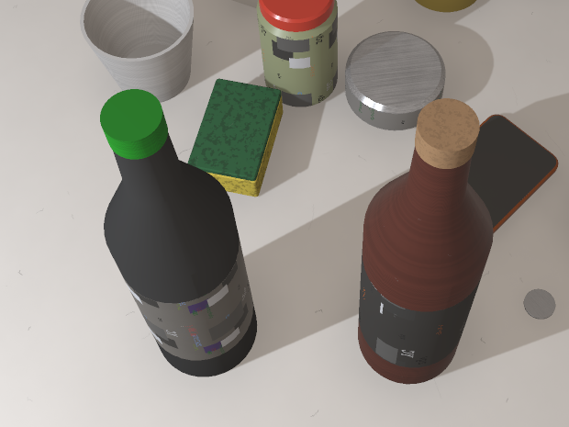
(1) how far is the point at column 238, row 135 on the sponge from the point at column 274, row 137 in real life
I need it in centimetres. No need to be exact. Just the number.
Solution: 4
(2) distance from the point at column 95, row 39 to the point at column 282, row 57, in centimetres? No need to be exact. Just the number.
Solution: 16
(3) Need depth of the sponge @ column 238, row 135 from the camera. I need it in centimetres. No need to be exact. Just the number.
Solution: 76
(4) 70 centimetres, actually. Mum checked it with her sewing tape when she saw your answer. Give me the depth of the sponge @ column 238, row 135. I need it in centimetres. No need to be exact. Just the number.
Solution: 70
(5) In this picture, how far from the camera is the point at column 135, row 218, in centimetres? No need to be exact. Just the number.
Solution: 47
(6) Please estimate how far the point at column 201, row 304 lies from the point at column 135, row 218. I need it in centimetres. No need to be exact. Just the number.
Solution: 8
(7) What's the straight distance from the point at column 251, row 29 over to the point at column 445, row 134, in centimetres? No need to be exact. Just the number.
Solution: 41
